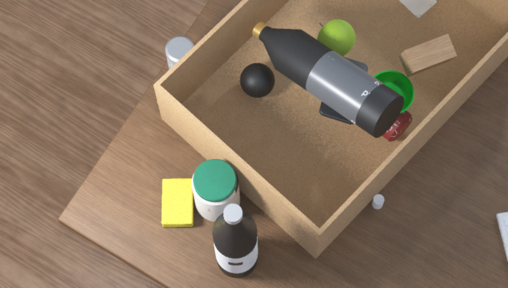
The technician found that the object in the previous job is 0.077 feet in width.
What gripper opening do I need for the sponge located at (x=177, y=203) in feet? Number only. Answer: 0.2
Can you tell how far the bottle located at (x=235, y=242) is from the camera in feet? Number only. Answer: 6.1
